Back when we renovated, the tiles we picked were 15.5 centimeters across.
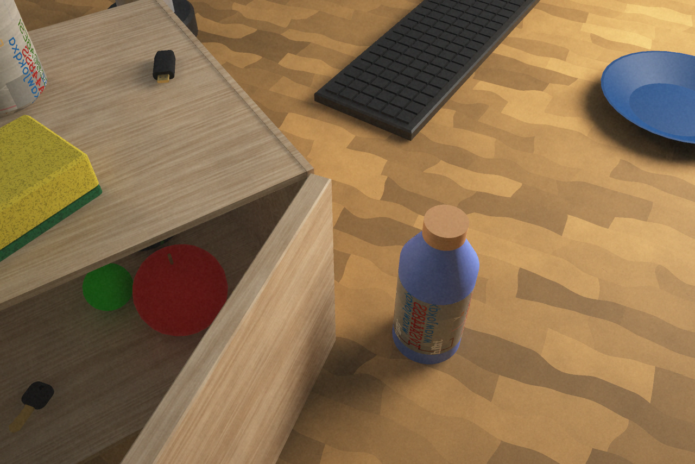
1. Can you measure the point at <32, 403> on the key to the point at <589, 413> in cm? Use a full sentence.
The Euclidean distance from the point at <32, 403> on the key to the point at <589, 413> measures 42 centimeters.
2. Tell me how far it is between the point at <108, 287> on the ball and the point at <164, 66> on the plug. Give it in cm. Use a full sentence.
Going straight from the point at <108, 287> on the ball to the point at <164, 66> on the plug covers 18.4 centimeters.
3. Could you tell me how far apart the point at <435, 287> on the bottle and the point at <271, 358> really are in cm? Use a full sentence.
The distance from the point at <435, 287> on the bottle to the point at <271, 358> is 12.6 centimeters.
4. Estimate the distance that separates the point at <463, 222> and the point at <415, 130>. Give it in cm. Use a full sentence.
A string stretched from the point at <463, 222> to the point at <415, 130> would measure 28.4 centimeters.
